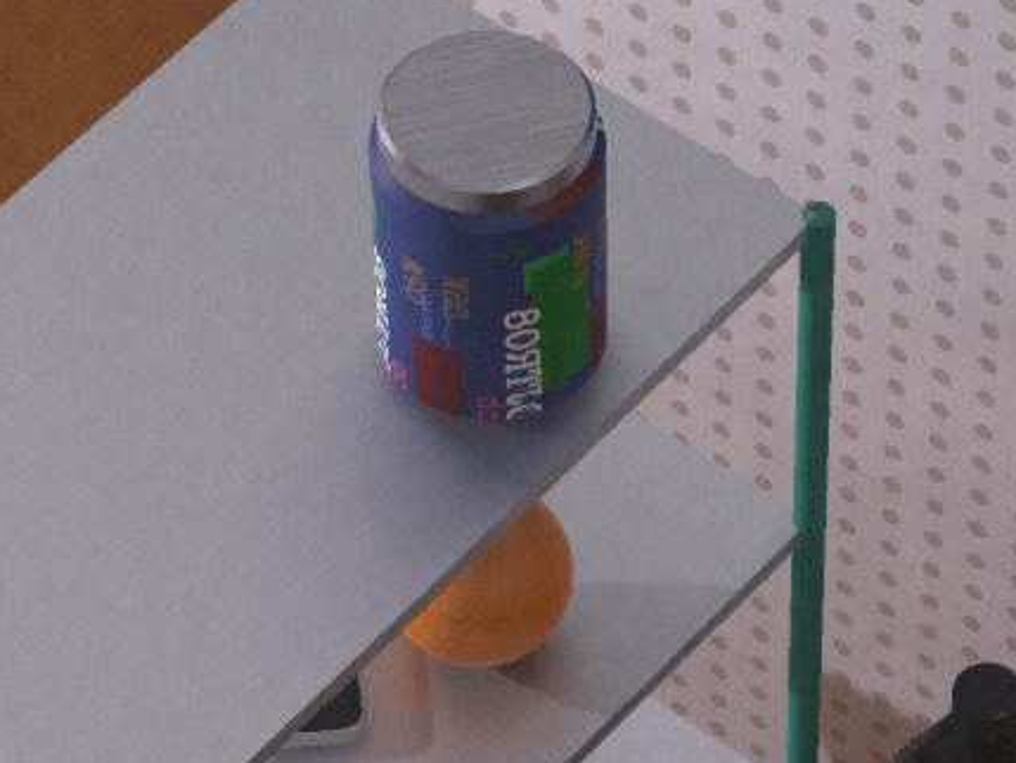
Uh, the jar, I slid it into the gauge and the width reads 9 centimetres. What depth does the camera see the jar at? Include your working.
True size ≈ 9.0 cm, as given
Opposite edges: (373, 226), (605, 223)
Size in pixels = √((605 − 373)² + (226 − 223)²) = 232 px
Focal length ≈ 6580 px
Distance from the camera = focal length × true size ÷ size in pixels = 6580 × 9.0 ÷ 232 = 255.3 cm
